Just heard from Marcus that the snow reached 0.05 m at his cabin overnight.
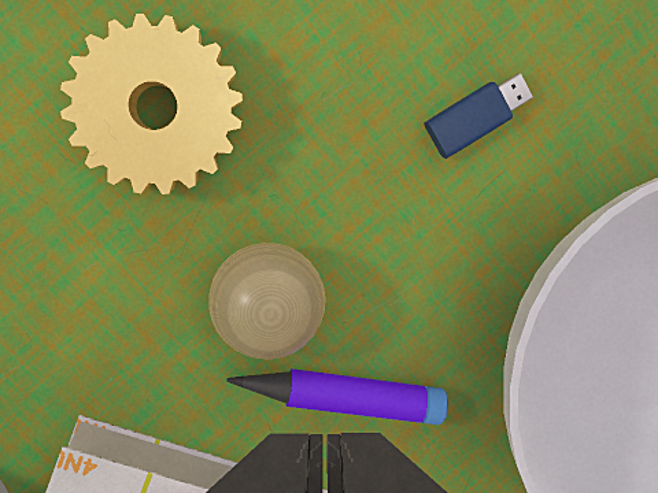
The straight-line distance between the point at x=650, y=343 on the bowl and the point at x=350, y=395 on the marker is 0.134 m.
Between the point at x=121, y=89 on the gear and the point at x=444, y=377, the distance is 0.172 m.
